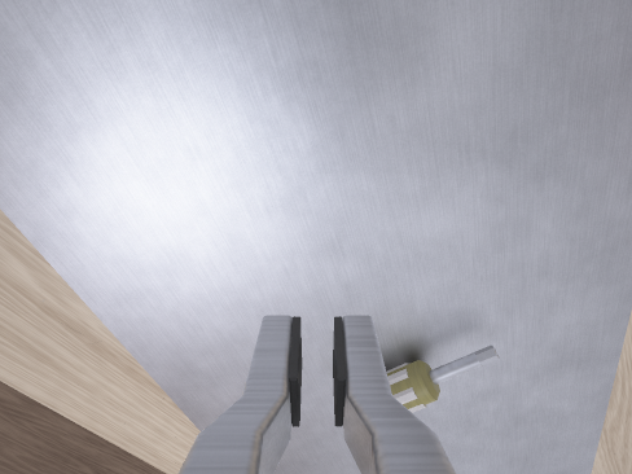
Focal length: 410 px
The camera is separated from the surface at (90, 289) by 200 millimeters.
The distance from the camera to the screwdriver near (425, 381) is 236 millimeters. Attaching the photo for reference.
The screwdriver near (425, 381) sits 236 millimeters from the camera.
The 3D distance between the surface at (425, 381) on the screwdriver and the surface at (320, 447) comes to 126 millimeters.
